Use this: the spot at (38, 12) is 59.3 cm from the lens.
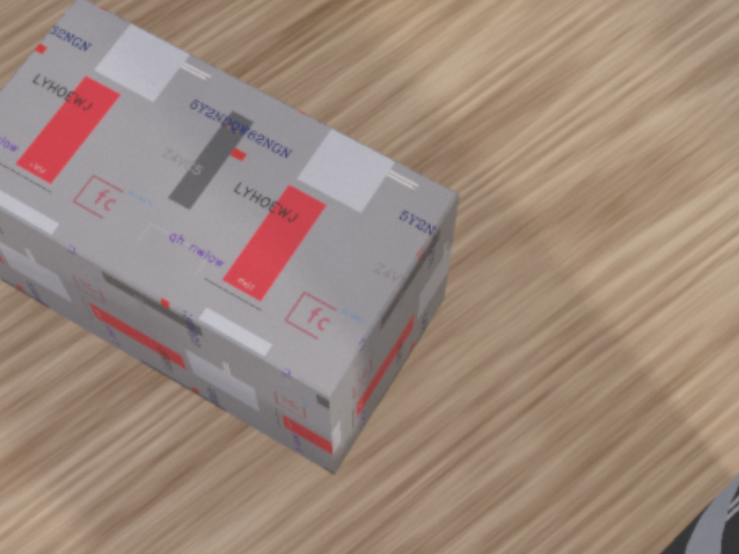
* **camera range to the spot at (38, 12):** 59.3 cm
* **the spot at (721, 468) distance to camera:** 50.7 cm
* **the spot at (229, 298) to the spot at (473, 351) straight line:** 13.2 cm
